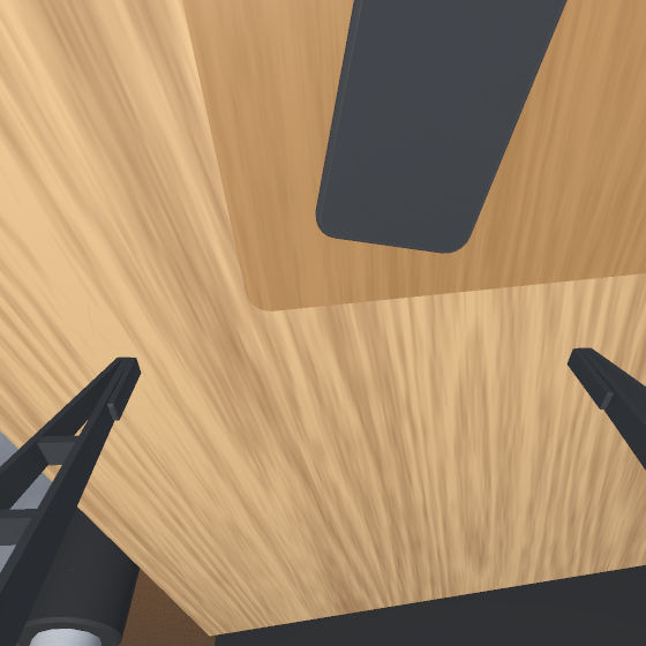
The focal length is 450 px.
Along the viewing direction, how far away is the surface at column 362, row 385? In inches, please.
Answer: ~10 inches
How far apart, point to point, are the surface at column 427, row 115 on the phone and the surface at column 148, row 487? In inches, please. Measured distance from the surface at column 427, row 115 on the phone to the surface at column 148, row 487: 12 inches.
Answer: 12 inches
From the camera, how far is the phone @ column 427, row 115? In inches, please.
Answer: ~7 inches
